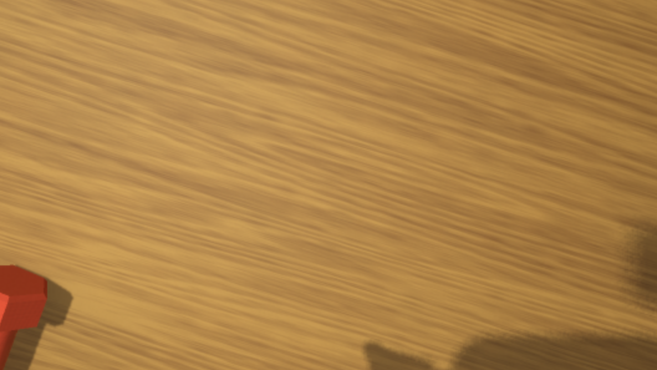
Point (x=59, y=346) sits 0.267m from the camera.
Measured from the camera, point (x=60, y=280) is 0.262m away.
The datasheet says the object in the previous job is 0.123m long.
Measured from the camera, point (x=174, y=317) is 0.263m away.
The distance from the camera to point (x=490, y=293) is 0.257m.
